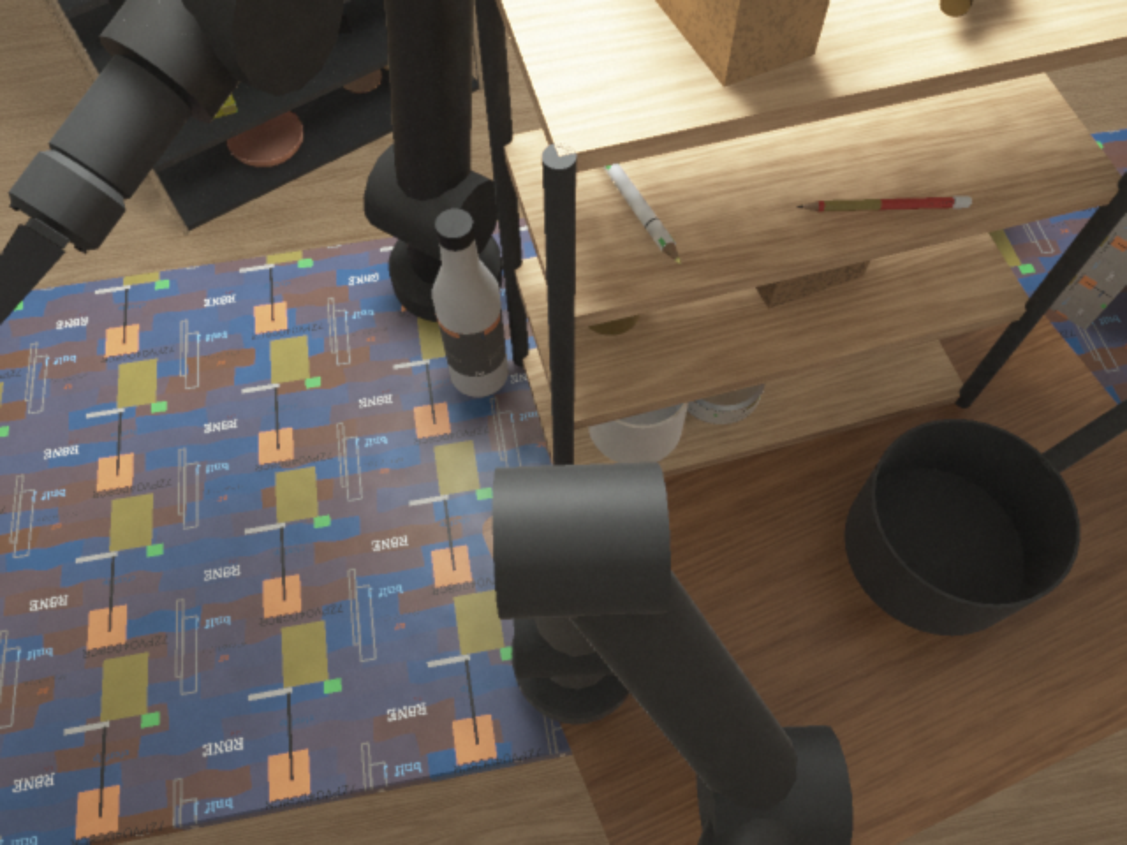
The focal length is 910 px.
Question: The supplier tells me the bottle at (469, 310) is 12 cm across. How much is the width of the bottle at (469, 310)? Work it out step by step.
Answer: Actual span ≈ 12.0 cm (given)
So the width is 12.0 cm.
